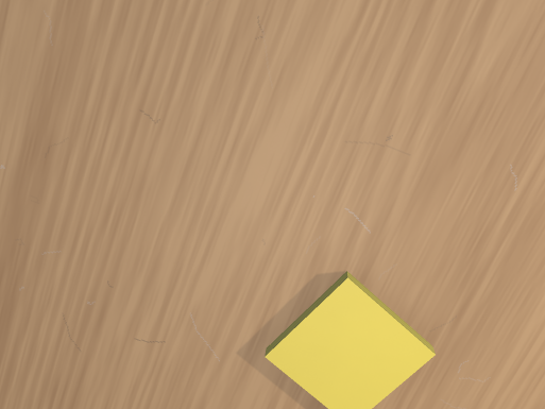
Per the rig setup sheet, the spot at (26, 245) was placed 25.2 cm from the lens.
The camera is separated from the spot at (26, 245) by 25.2 cm.
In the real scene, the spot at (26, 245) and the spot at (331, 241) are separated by 13.5 cm, point to point.
